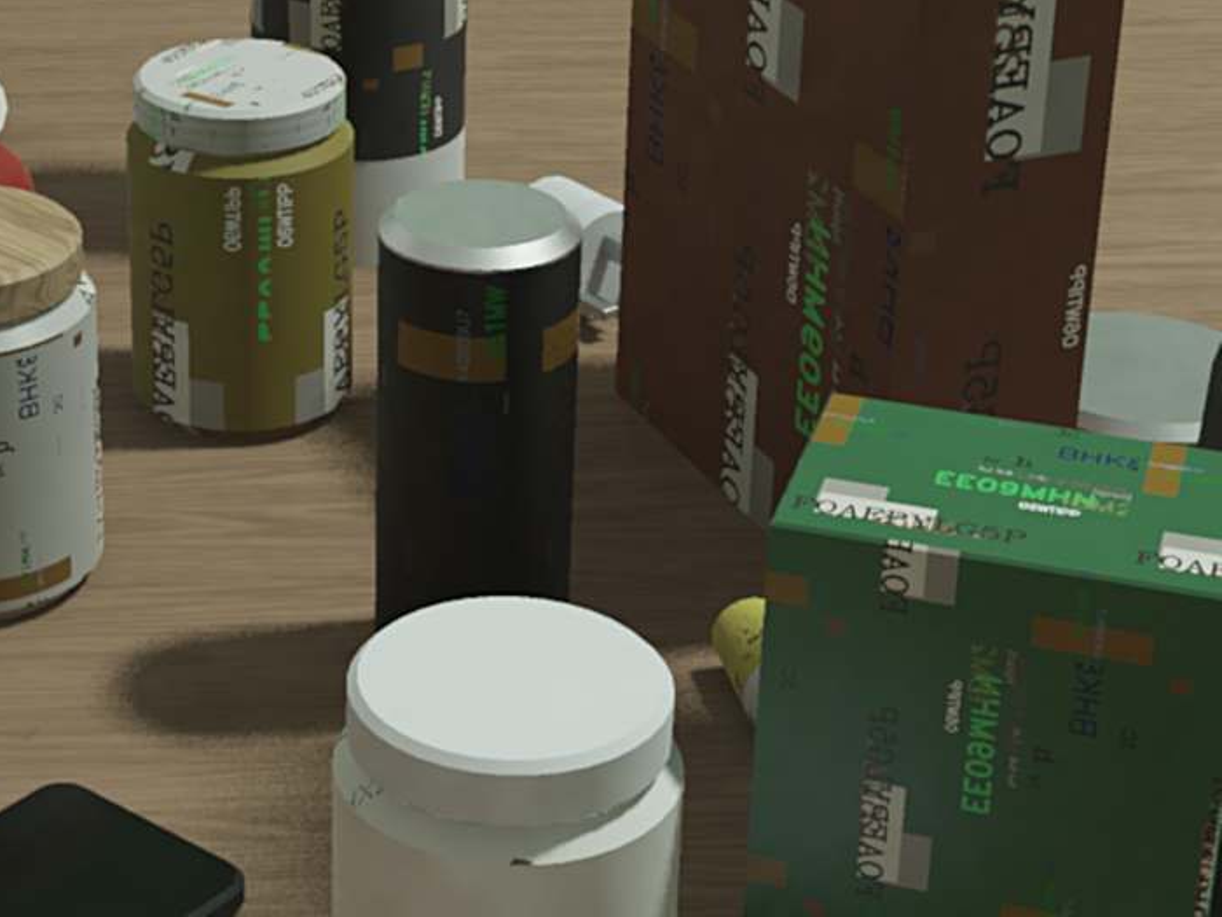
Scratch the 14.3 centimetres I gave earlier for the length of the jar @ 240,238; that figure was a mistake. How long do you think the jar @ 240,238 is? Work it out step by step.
Depth ≈ 99.0 cm
Endpoints: (240, 41), (240, 437)
Apparent span = 437 - 41 = 396 px
Focal length ≈ 3180 px
Actual span = depth · apparent span / focal length = 99.0 · 396 / 3180 = 12.3 cm
